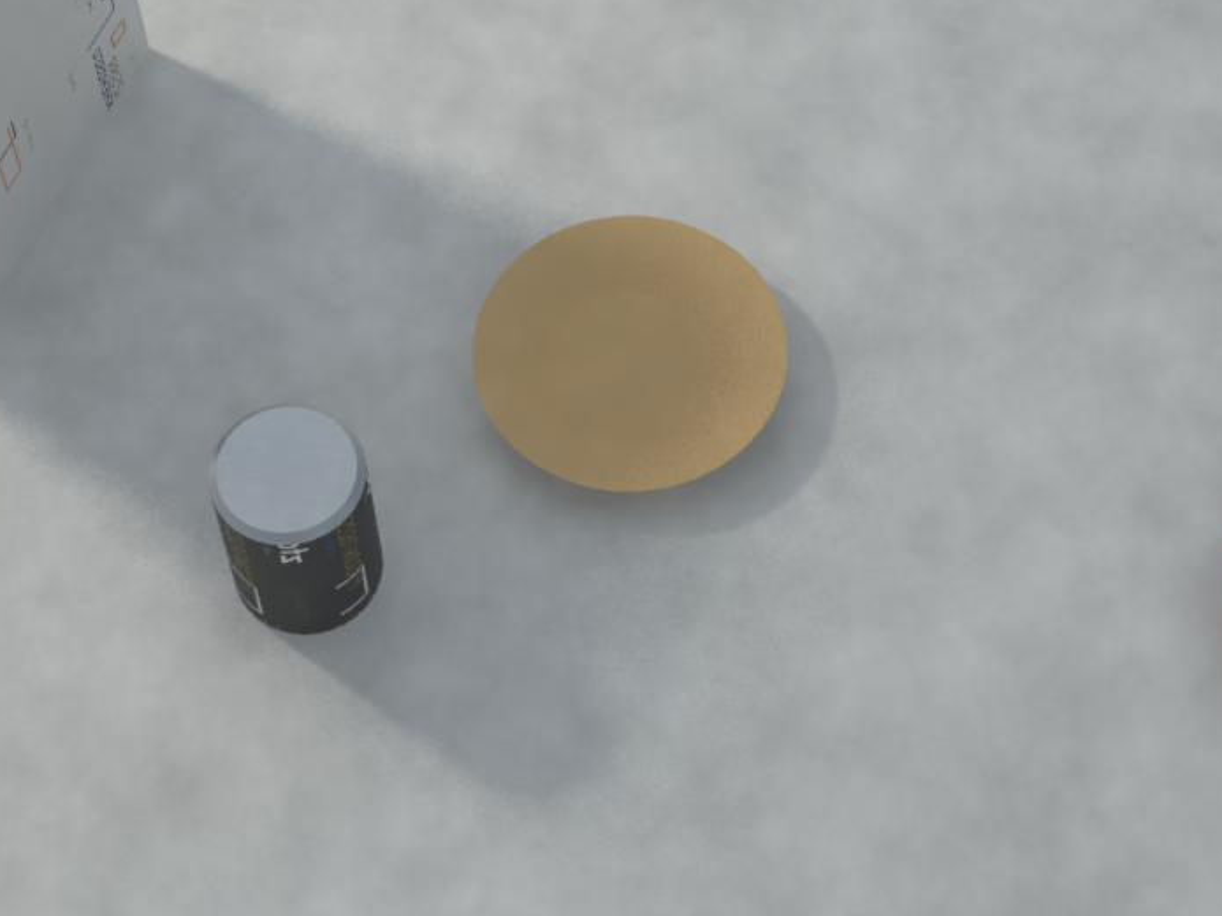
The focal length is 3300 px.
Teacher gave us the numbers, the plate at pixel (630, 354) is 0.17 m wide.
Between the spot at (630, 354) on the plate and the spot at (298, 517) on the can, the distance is 0.25 m.
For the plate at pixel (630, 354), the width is 0.17 m.
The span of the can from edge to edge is 0.08 m.
